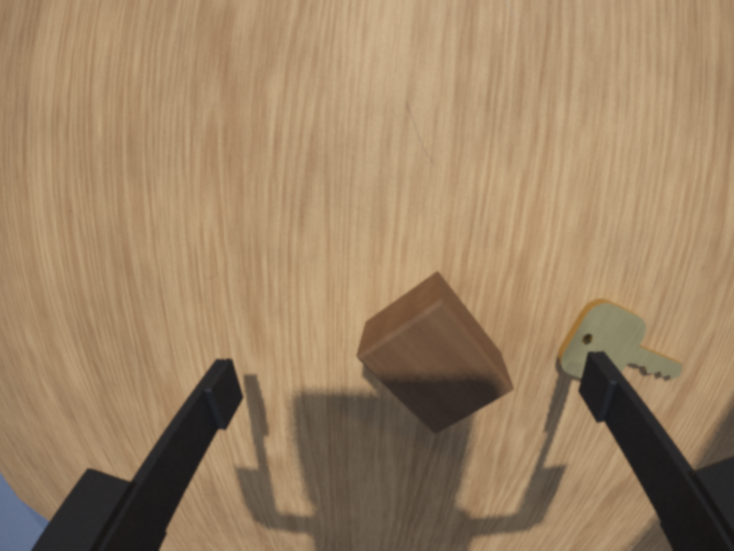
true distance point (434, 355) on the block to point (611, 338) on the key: 6.1cm
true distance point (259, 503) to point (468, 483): 9.9cm
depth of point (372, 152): 9.3cm
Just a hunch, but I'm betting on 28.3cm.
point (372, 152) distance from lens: 9.3cm
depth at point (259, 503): 15.2cm
